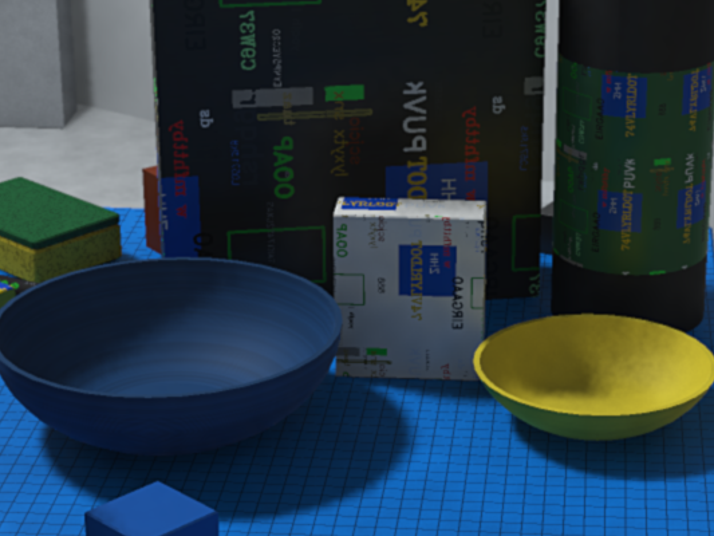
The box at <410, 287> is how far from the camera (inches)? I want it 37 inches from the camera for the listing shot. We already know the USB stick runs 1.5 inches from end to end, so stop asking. 44.2 inches
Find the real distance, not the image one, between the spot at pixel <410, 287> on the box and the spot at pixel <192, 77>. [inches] 6.7 inches
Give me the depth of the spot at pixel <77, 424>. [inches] 40.1 inches
